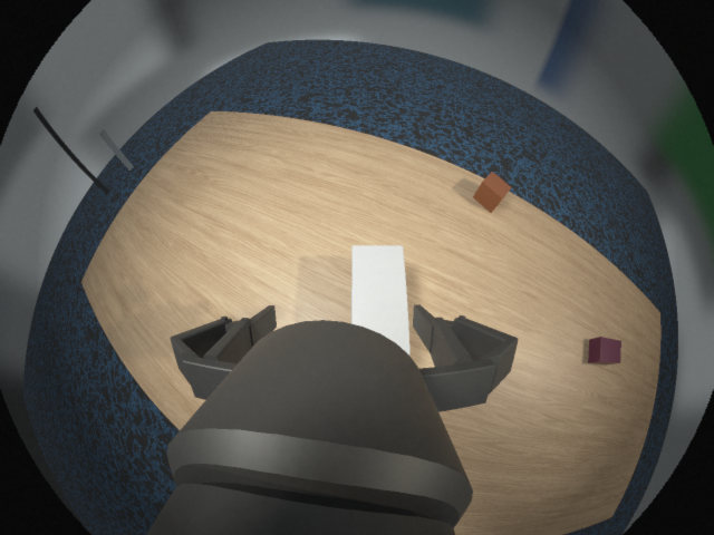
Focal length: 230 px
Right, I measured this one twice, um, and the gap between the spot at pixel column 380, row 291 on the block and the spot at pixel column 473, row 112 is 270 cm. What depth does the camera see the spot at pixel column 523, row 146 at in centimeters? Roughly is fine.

175

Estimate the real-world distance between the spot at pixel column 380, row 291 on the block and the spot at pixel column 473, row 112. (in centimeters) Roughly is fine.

270

